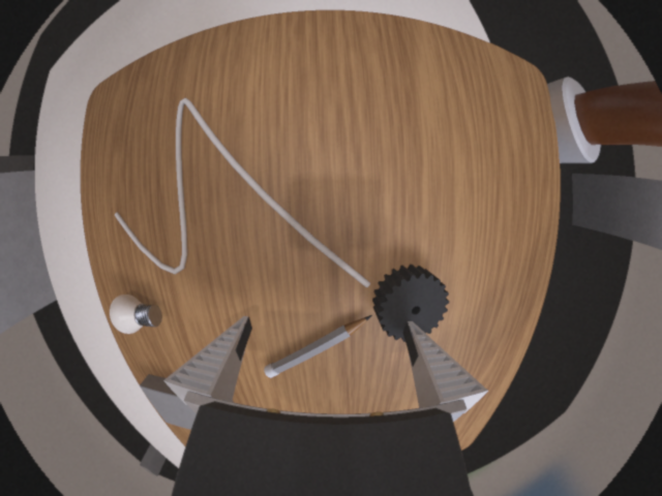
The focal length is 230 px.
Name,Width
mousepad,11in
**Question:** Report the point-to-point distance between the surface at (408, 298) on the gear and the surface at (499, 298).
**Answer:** 3.9in.

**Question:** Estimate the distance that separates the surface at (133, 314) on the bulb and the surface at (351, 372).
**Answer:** 6.7in.

